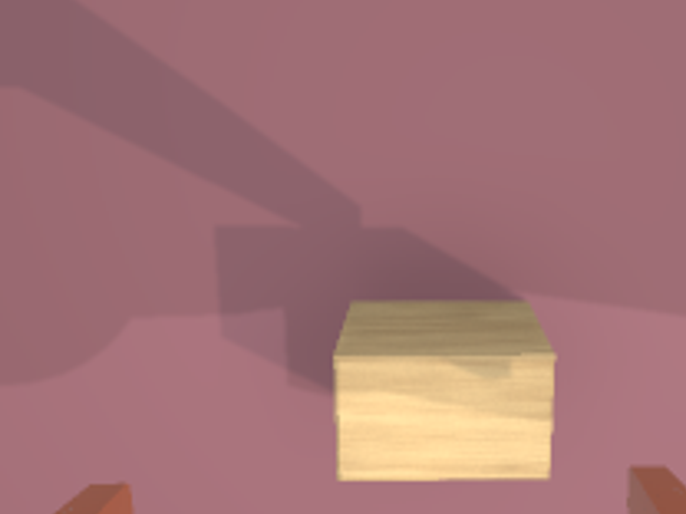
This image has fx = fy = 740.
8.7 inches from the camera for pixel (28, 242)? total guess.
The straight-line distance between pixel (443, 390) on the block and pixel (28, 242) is 4.6 inches.
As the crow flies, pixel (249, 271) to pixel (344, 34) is 2.6 inches.
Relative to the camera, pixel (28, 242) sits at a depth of 8.2 inches.
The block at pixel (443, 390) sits 6.2 inches from the camera.
